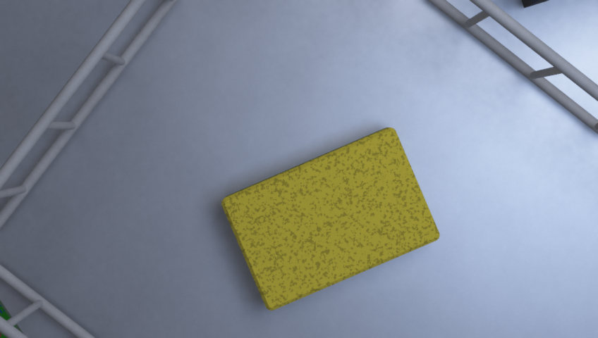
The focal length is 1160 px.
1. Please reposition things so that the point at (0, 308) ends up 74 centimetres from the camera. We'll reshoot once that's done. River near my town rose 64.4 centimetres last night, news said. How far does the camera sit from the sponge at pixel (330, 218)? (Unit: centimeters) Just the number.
68.9
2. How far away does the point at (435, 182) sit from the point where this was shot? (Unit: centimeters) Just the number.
71.3
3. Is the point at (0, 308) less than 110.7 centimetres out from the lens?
no
